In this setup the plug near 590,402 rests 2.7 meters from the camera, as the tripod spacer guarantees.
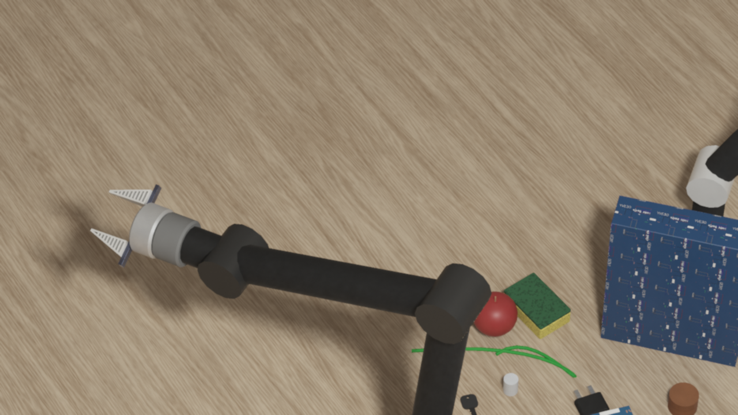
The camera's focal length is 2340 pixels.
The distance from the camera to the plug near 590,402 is 2.7 meters.
